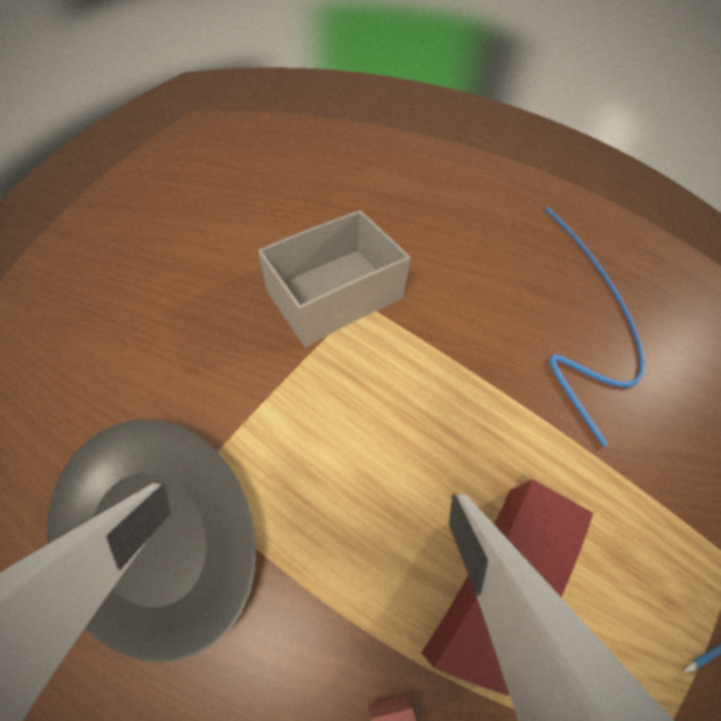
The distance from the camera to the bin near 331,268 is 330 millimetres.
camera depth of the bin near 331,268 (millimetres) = 330
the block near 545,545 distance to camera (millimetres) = 182
